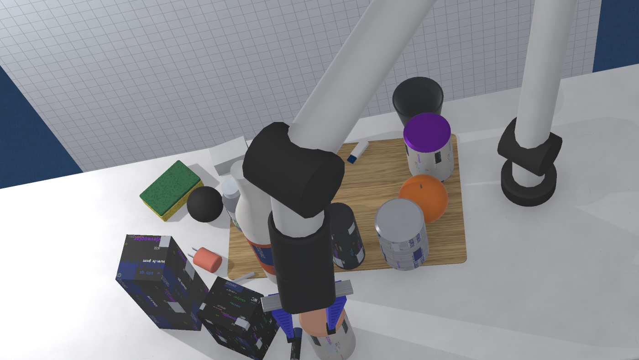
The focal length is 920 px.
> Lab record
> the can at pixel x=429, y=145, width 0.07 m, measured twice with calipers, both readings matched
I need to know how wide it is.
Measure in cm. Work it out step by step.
True span ≈ 7.0 cm (from the question)
No estimate is needed, so the answer is 7.0 cm.
